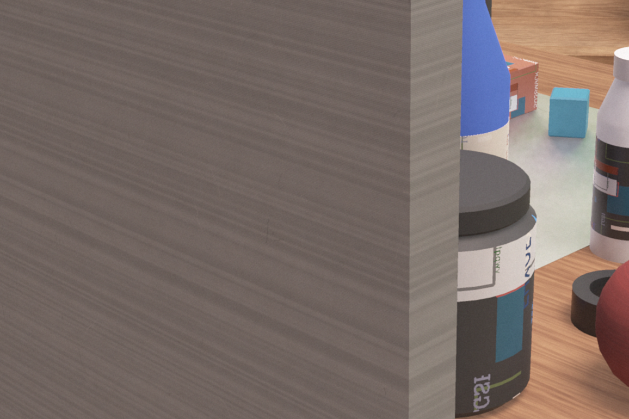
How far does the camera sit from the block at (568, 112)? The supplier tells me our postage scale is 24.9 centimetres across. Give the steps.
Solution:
Physical size: about 2.8 cm
Endpoints: (549, 111), (588, 113)
Apparent size = sqrt((588 - 549)^2 + (113 - 111)^2) = 39 px
Focal length: about 1440 px
Distance = focal length * physical size / apparent size = 1440 * 2.8 / 39 = 103.4 cm
